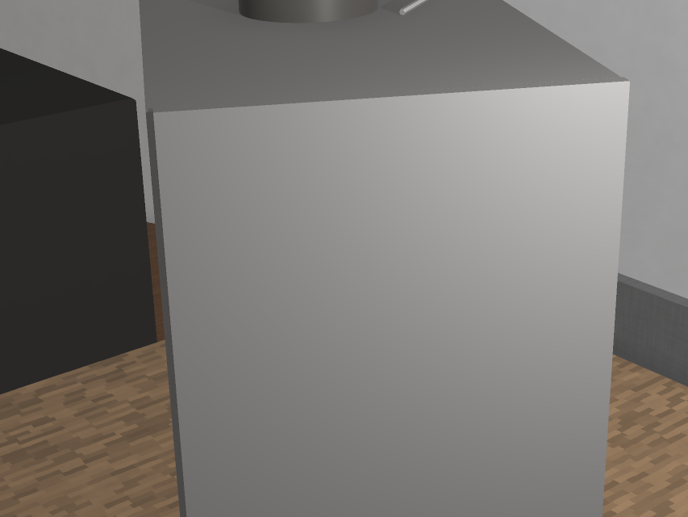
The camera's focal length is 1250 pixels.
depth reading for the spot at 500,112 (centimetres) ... 61.1
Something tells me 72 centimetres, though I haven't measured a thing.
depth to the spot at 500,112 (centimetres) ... 61.1
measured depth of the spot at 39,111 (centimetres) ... 193.5
